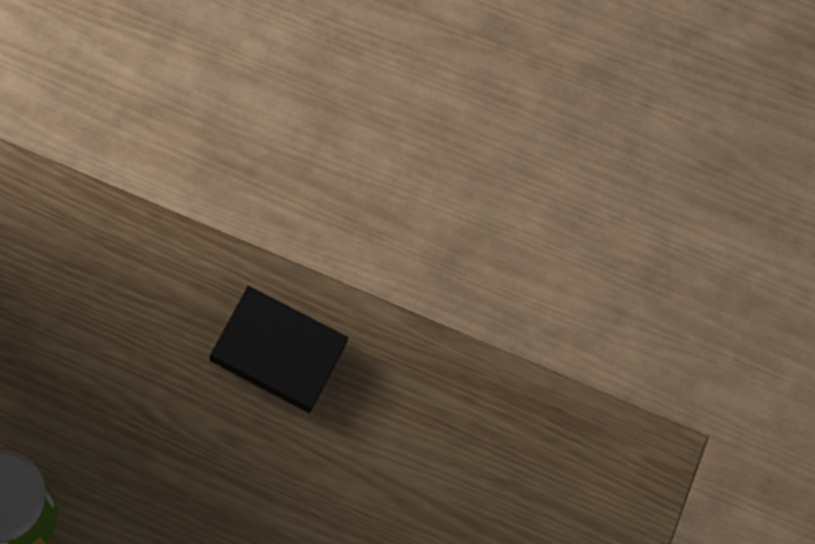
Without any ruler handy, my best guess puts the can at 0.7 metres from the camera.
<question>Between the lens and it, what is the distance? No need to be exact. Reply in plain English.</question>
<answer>The depth is 1.2 metres.</answer>
